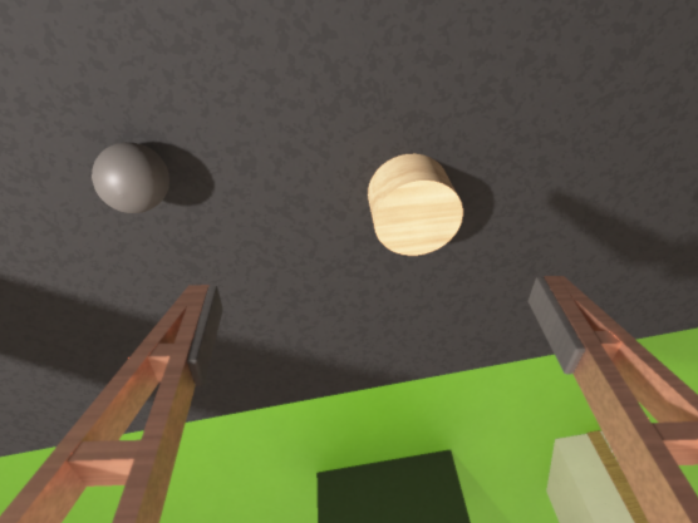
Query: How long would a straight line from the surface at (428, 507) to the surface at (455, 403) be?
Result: About 514 mm
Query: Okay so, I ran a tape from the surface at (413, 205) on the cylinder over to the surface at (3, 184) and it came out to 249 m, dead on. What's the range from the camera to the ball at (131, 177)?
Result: About 237 mm
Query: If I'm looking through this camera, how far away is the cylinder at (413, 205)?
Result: About 263 mm
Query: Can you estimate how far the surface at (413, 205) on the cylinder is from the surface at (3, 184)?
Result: I think there's been a mix-up: it looks like 249 mm, not 249 m.
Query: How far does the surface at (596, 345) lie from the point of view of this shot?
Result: About 88 mm
